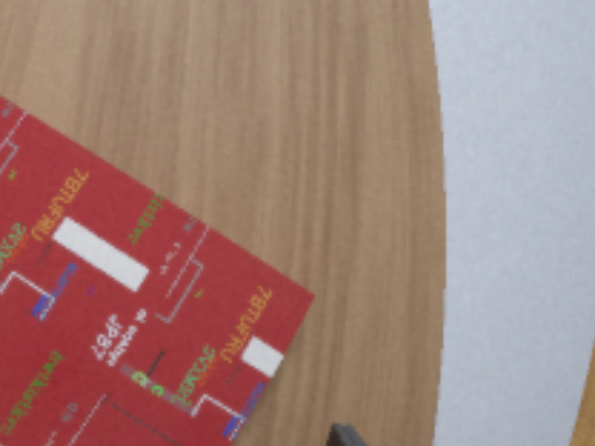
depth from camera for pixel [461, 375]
10 in

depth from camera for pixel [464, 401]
10 in

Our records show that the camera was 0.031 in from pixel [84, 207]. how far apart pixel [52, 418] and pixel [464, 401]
6 in

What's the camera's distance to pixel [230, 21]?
9 in

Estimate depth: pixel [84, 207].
Roughly 7 in. The 0.031 in figure must have the wrong number or unit.

